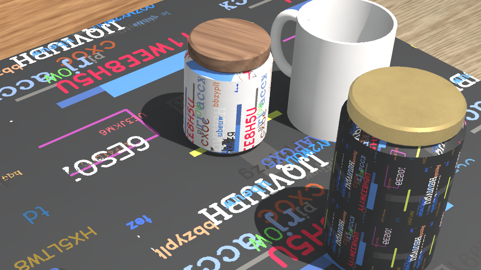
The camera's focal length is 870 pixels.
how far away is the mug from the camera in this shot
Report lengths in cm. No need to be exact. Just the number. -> 73
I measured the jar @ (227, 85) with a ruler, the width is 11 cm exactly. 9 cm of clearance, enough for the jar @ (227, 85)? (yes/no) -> No
